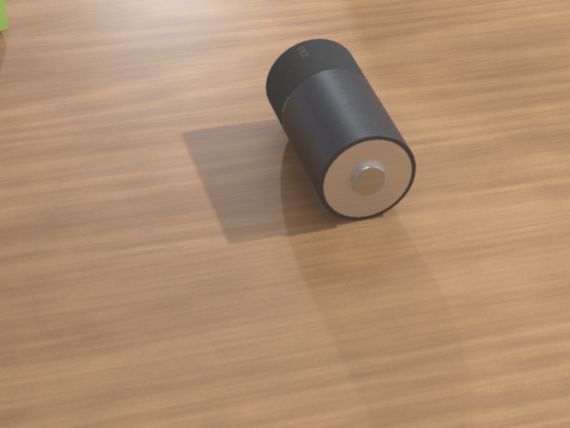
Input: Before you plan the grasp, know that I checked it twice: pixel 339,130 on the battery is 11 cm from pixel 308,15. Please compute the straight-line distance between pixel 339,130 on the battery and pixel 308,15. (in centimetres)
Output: 11 centimeters
